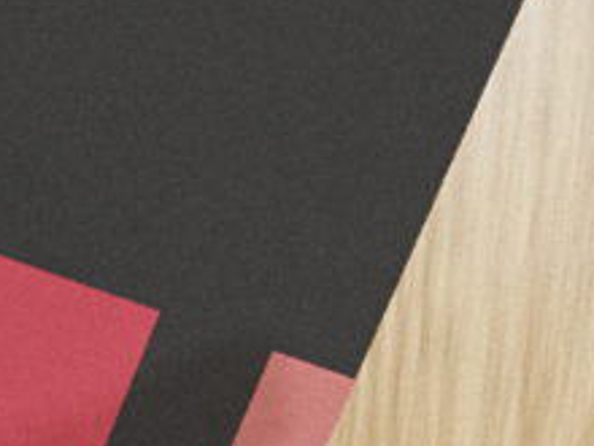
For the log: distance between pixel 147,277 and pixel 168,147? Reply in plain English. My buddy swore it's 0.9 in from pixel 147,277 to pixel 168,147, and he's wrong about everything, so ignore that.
As the crow flies, pixel 147,277 to pixel 168,147 is 0.7 in.
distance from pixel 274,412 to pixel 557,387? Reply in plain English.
From pixel 274,412 to pixel 557,387 it is 1.7 in.
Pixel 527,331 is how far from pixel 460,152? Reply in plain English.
The segment joining pixel 460,152 and pixel 527,331 has a length of 1.1 in.
